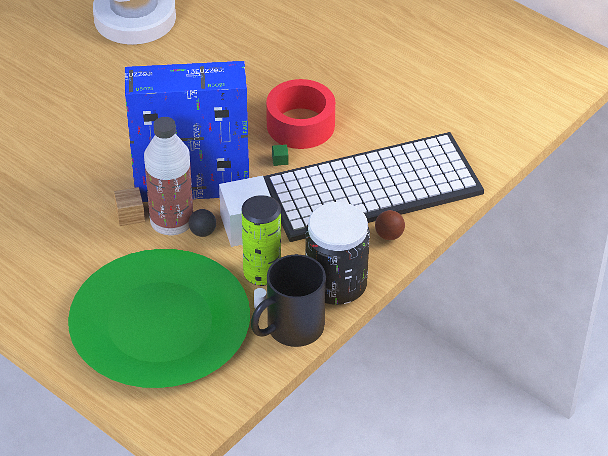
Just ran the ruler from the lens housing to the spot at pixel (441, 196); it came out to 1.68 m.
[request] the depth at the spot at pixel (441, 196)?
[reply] 1.68 m
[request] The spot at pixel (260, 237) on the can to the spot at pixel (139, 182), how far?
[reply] around 0.18 m
